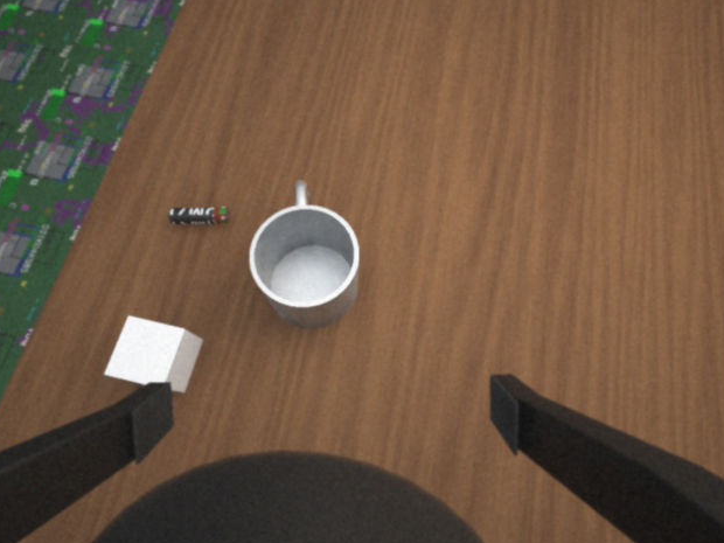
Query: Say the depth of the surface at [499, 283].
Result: around 390 millimetres
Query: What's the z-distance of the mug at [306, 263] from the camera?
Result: around 388 millimetres
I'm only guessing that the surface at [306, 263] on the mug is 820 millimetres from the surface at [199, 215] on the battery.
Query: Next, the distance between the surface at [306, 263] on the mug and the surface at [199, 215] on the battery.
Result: around 104 millimetres
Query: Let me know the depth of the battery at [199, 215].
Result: around 391 millimetres
